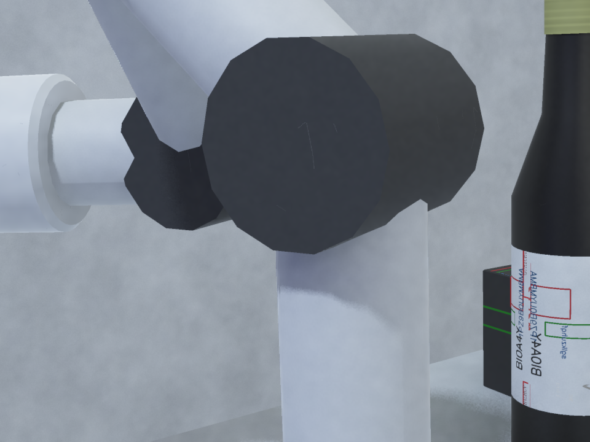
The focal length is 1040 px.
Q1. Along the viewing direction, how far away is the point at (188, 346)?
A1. 929 mm.

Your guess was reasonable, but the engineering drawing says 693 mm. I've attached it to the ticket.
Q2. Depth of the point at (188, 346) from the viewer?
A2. 693 mm.

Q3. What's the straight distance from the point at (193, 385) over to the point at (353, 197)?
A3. 512 mm.

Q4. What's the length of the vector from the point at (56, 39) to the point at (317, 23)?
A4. 421 mm.

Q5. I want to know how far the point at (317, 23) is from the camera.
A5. 225 mm.

